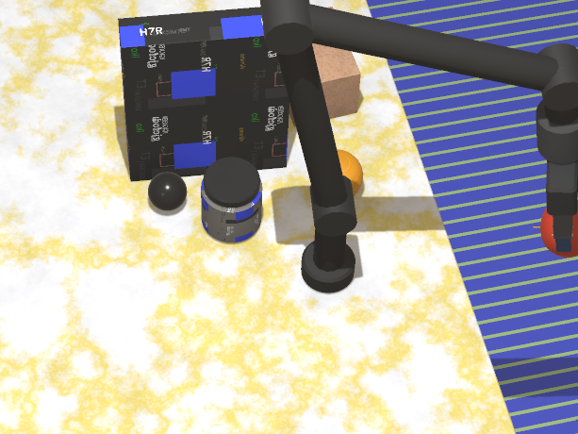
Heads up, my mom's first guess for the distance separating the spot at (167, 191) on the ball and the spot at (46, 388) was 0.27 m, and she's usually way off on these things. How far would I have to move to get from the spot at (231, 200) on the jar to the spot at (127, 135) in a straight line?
approximately 0.18 m
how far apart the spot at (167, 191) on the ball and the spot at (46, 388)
approximately 0.34 m
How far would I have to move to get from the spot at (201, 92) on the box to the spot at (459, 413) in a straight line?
approximately 0.57 m
